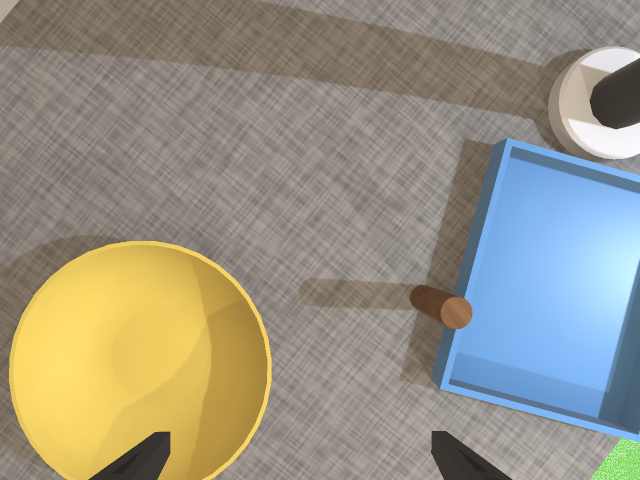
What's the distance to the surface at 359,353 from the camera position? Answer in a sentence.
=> Seen from the camera, the surface at 359,353 lies at a depth of 39.3 cm.
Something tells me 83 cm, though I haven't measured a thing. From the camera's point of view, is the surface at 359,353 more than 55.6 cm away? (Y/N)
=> N.
